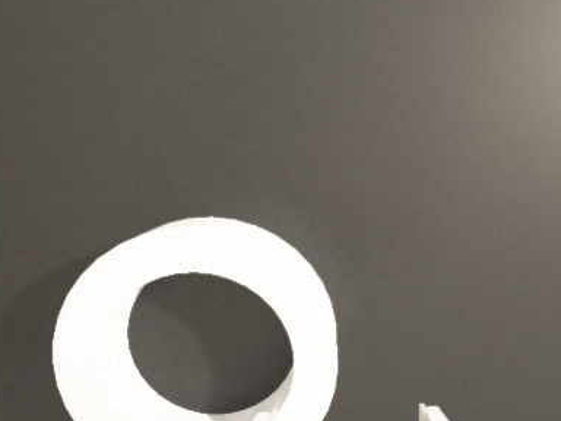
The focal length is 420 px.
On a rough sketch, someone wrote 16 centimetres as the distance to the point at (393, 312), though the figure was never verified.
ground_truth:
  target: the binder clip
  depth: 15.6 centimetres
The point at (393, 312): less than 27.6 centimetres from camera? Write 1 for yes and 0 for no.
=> 1
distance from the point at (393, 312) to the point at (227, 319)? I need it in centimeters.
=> 7.5 centimetres
